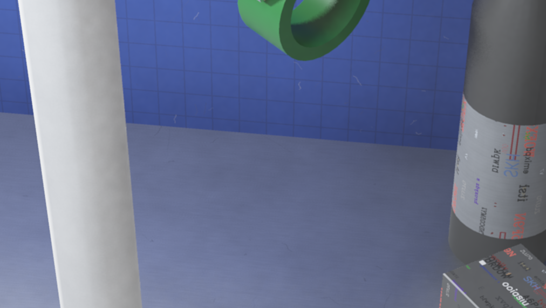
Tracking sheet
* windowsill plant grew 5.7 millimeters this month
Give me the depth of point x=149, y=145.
1399 millimeters.
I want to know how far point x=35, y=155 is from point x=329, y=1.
359 millimeters.
